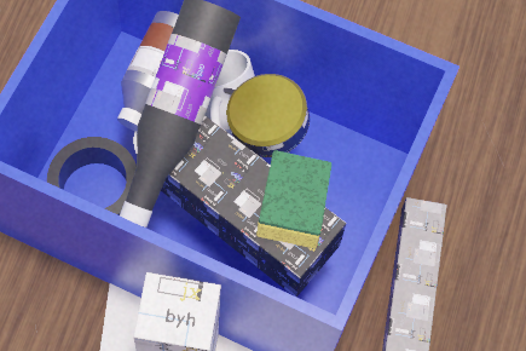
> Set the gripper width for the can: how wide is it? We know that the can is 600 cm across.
About 8 cm, going by the photo. Is 600 cm a typo?
